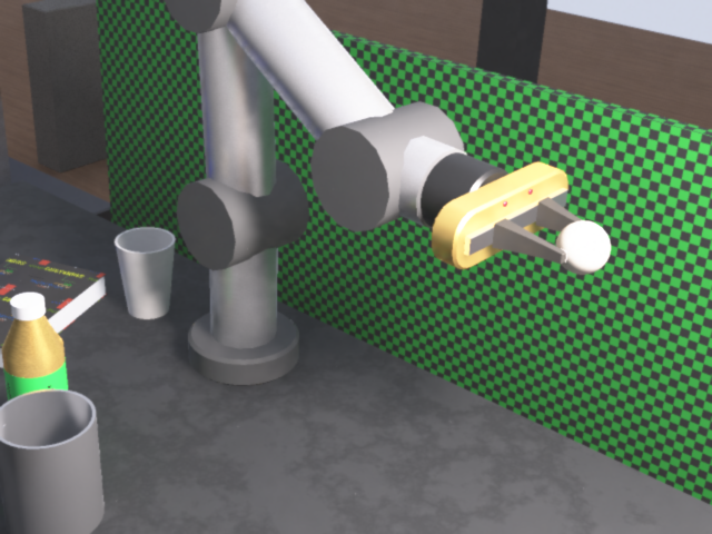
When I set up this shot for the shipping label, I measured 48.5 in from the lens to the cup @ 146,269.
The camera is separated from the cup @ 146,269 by 48.5 in.
